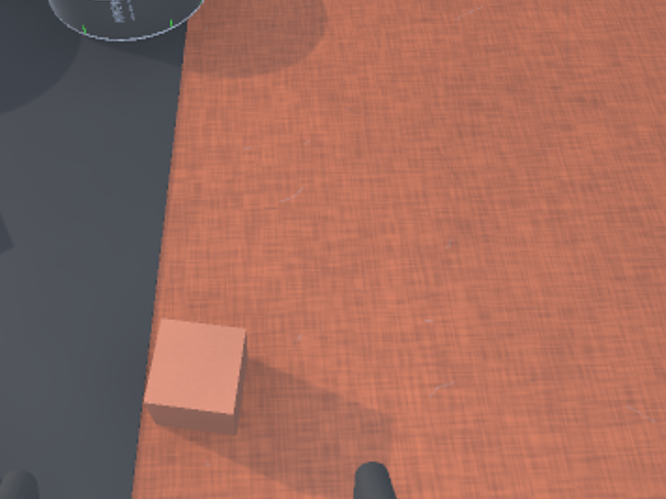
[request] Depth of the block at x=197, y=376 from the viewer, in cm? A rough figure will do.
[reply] 23cm
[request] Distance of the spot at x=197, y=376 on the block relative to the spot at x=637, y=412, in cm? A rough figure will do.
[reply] 16cm
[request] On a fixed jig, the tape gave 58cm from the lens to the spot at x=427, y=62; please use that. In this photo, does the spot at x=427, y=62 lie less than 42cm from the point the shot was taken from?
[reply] no
